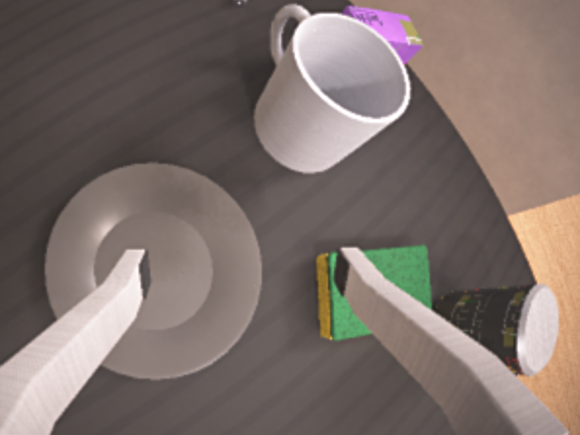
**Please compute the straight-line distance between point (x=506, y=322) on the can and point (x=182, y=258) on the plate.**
9.9 inches.

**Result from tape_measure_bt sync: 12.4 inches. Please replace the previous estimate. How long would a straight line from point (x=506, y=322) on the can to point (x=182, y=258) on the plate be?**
12.4 inches.

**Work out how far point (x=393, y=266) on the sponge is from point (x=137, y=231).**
9.9 inches.

